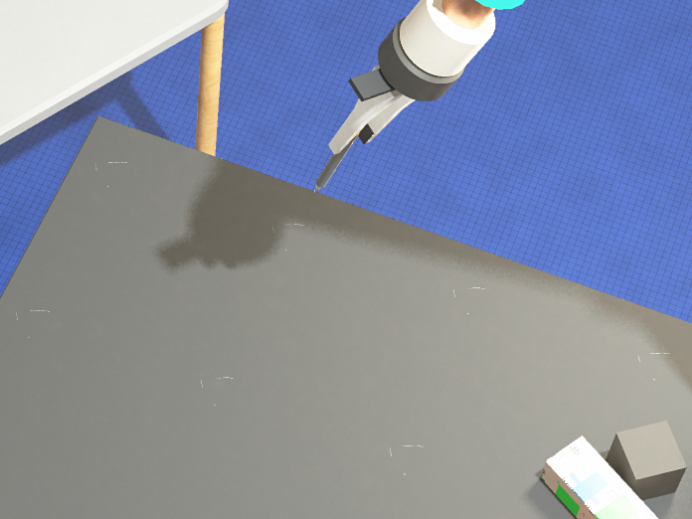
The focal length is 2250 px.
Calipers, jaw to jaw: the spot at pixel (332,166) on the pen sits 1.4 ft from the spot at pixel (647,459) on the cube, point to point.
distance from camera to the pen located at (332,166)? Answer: The camera is 6.8 ft from the pen located at (332,166).
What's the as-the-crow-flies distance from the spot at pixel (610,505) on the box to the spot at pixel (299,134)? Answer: I get 3.9 ft.
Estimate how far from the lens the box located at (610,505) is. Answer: It's 7.1 ft away.
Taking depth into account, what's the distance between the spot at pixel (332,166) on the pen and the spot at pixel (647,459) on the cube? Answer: Straight line: 1.4 ft.
